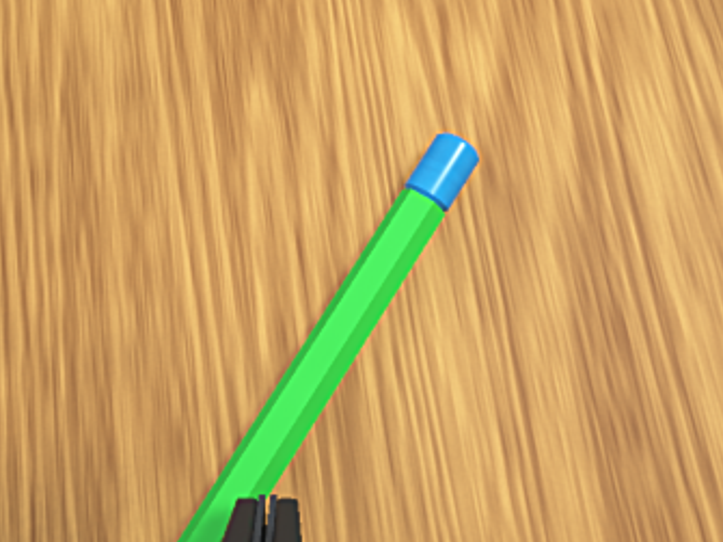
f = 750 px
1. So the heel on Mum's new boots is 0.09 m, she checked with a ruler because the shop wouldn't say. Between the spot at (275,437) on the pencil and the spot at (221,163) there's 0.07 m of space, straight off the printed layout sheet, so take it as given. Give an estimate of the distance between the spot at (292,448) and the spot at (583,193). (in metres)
0.087 meters.
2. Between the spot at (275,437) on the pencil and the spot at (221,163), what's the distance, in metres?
0.07 meters.
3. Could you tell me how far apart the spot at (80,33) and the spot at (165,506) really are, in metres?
0.127 meters.
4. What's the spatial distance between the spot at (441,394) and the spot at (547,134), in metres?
0.066 meters.
